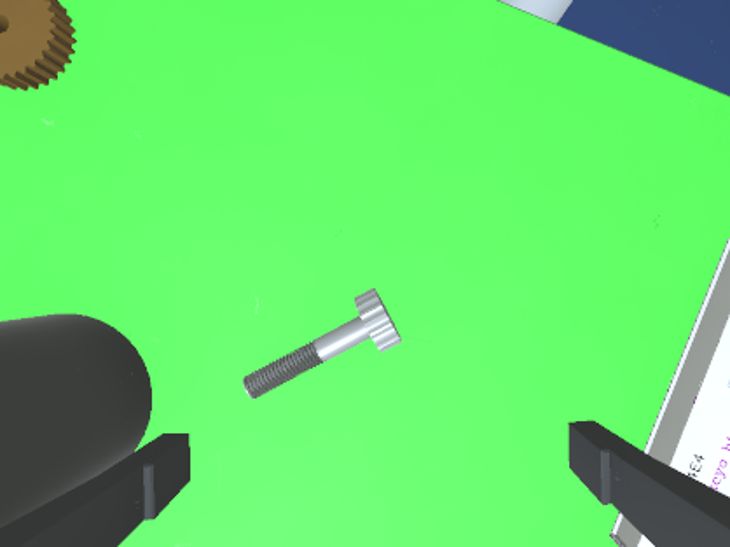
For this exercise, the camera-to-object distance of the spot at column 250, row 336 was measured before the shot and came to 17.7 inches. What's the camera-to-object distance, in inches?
17.7
